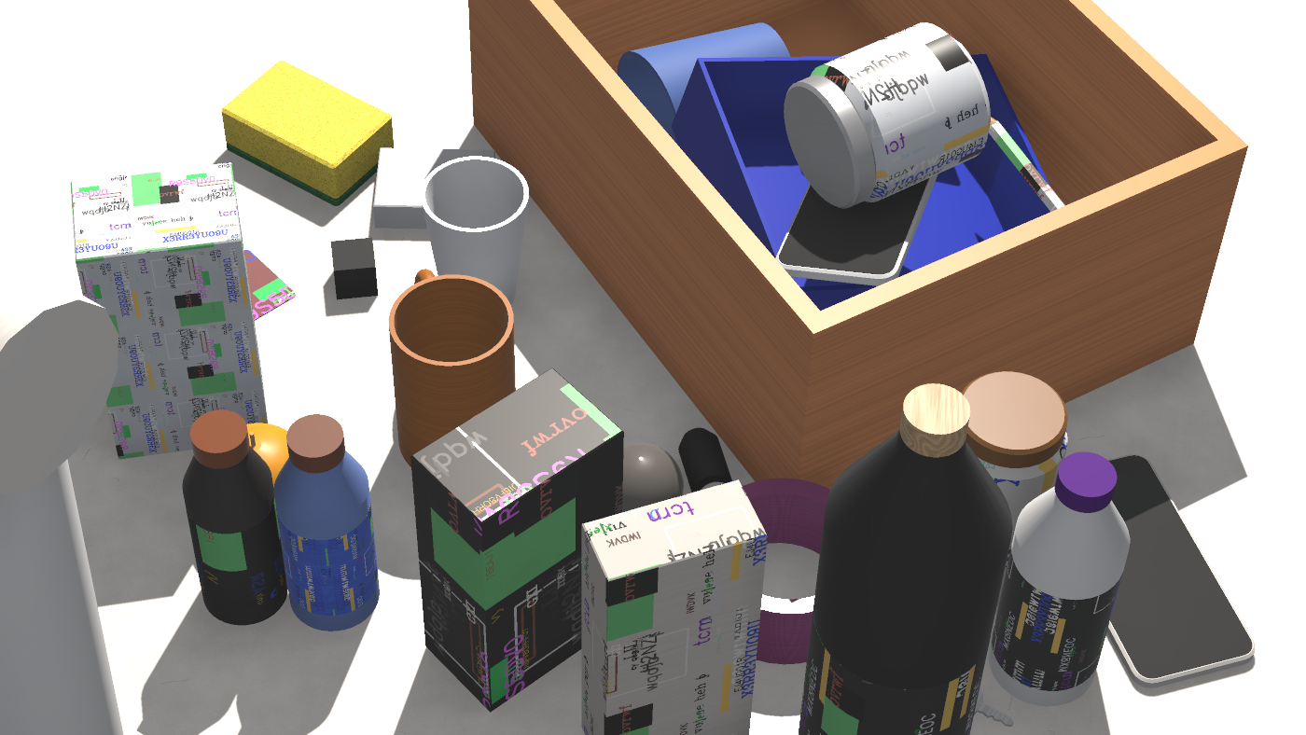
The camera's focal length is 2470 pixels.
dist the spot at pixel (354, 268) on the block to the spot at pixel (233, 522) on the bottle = 0.27 m.
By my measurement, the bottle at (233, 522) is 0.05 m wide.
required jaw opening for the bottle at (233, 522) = 0.05 m.
